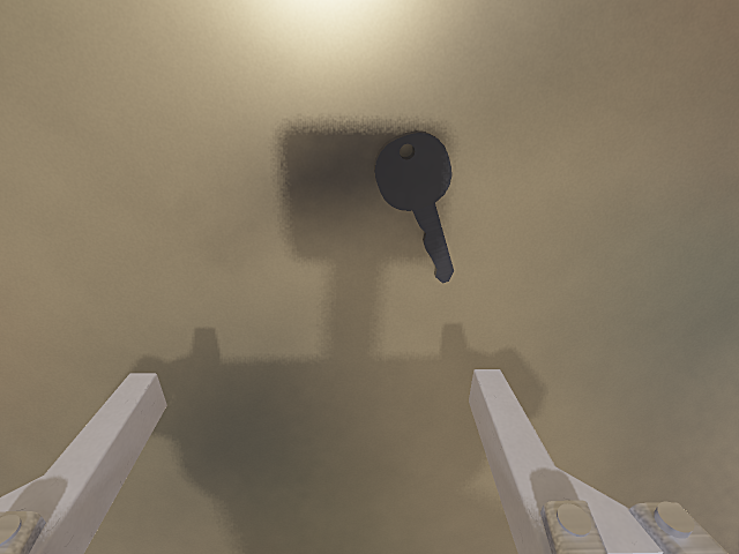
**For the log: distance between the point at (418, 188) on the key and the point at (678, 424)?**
156 mm

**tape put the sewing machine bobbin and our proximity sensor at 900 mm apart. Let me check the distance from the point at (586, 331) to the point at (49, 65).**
172 mm

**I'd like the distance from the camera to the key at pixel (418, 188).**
108 mm

